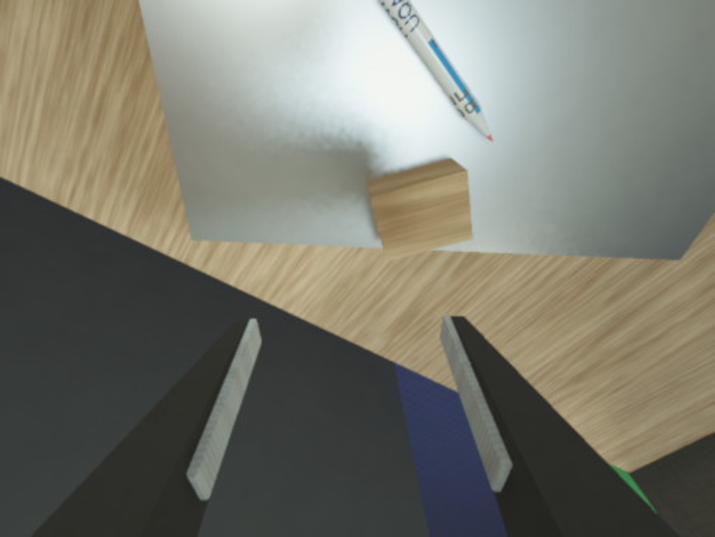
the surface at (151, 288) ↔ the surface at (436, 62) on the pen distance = 62.2 centimetres.
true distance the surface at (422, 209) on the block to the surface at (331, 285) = 8.1 centimetres.
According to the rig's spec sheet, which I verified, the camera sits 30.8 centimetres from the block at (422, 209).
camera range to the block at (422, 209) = 30.8 centimetres.
